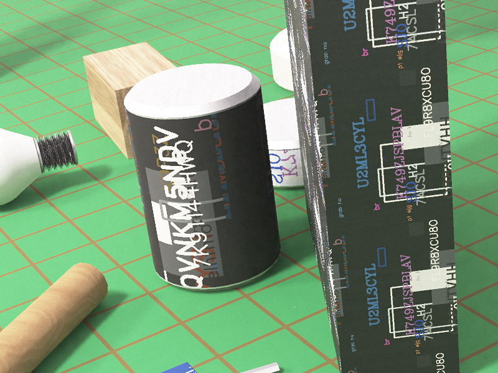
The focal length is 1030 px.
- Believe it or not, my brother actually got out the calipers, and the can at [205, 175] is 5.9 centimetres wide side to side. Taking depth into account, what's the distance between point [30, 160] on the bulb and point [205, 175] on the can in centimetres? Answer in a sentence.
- It comes to 16.4 centimetres.
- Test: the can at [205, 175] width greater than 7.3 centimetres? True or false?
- False
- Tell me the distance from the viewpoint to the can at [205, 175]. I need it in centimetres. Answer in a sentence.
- The camera is 43.8 centimetres from the can at [205, 175].
